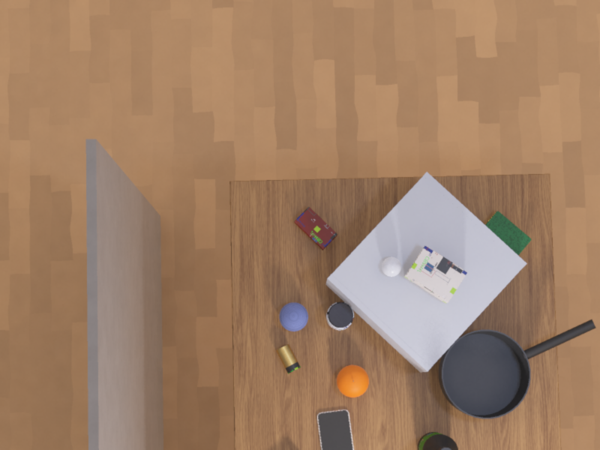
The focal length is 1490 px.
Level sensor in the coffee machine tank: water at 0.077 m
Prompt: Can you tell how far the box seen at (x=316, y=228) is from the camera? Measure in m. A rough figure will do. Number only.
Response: 3.5

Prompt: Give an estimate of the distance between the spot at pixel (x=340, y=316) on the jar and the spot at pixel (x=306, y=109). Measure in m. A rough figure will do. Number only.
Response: 1.1

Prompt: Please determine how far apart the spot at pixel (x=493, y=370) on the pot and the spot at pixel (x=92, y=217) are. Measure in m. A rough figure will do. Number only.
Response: 1.1

